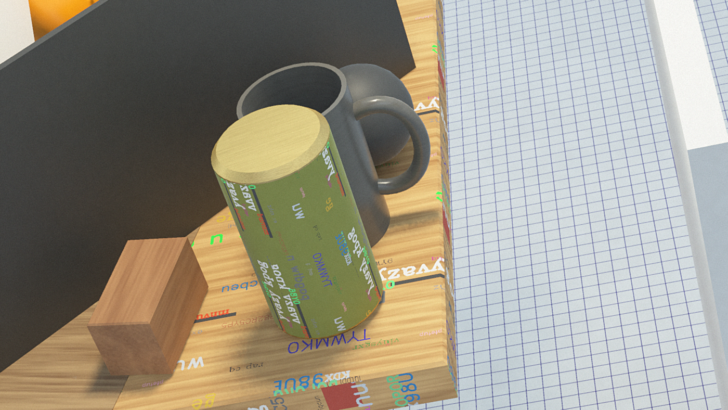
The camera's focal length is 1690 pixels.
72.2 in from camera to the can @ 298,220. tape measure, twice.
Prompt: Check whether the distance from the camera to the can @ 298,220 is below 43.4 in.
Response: Nope.

